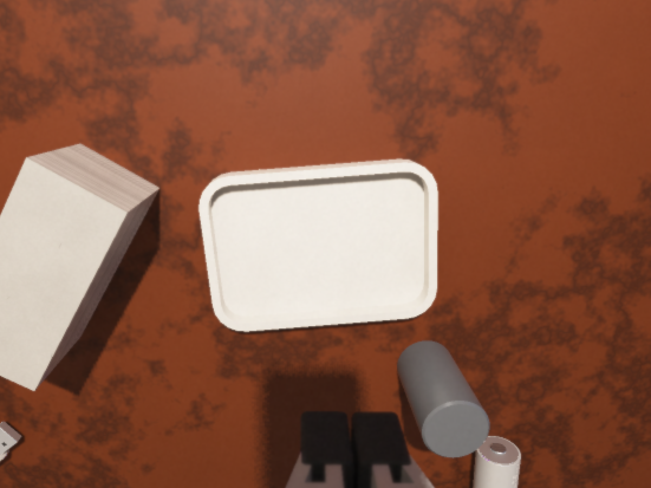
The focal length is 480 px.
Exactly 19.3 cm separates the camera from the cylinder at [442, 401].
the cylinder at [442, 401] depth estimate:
19.3 cm
